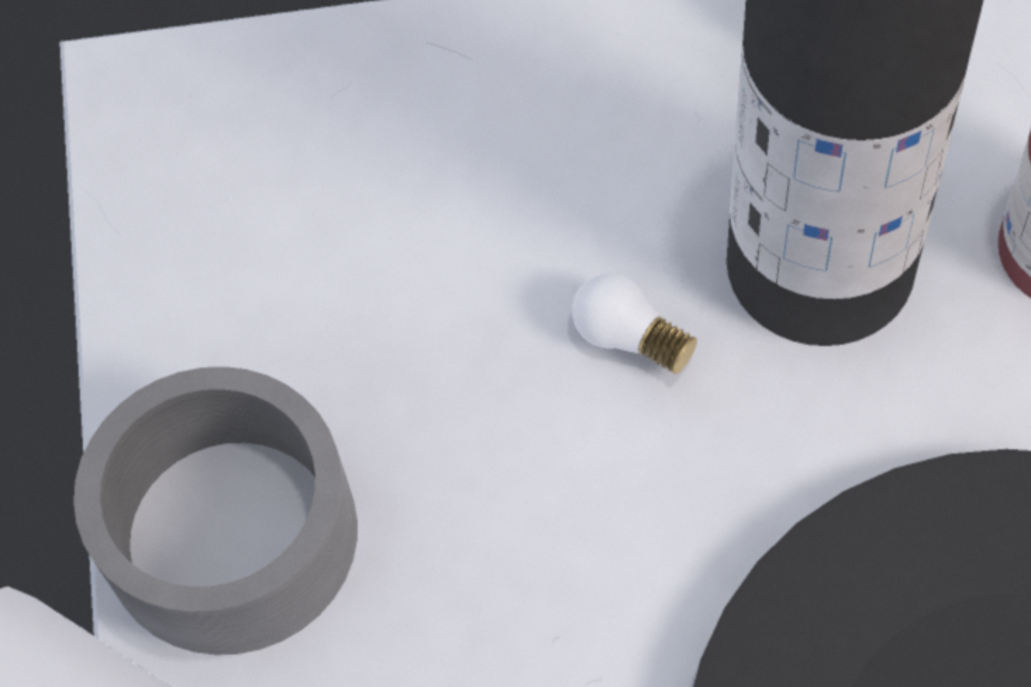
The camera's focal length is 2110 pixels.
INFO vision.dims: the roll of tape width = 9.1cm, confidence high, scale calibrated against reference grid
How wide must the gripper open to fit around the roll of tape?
Based on your figure, 9.1cm.
